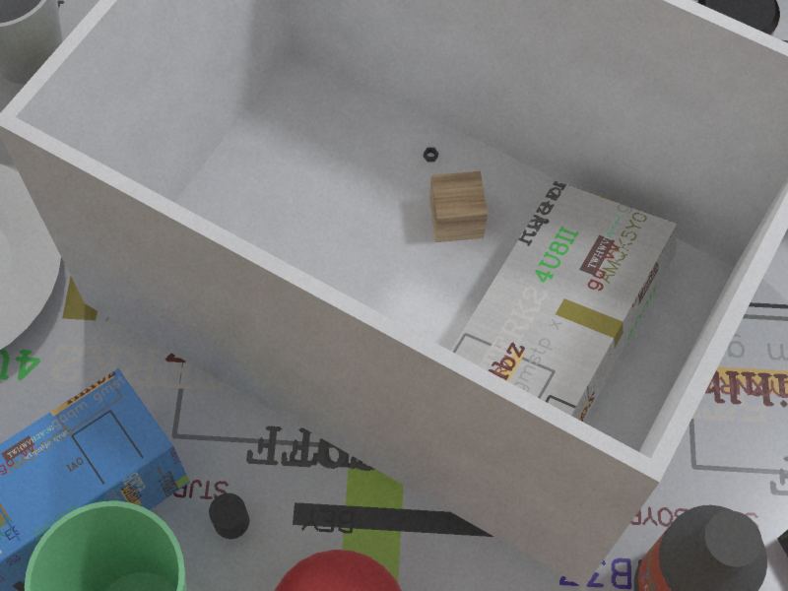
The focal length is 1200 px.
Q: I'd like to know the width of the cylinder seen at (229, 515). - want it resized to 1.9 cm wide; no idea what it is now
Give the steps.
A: Distance from the camera ≈ 73.5 cm
Edges: (213, 523), (245, 508)
Size in pixels = sqrt((245 - 213)^2 + (523 - 508)^2) = 35 px
Physical size = distance from the camera * size in pixels / focal length = 73.5 * 35 / 1200 = 2.1 cm
